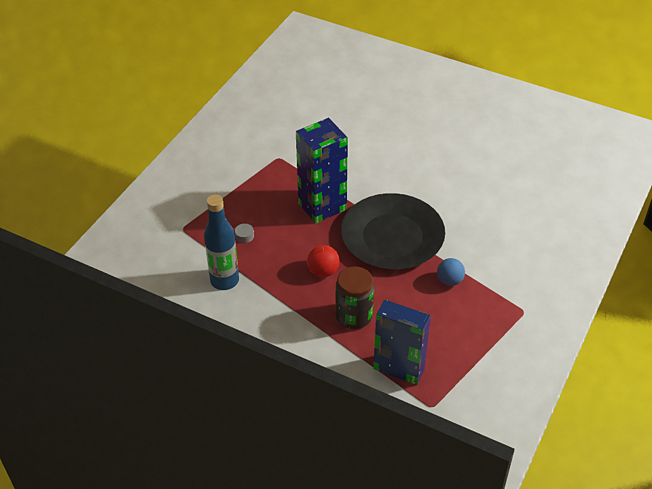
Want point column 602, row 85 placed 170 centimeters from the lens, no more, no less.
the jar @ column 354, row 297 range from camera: 189 centimeters
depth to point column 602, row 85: 364 centimeters
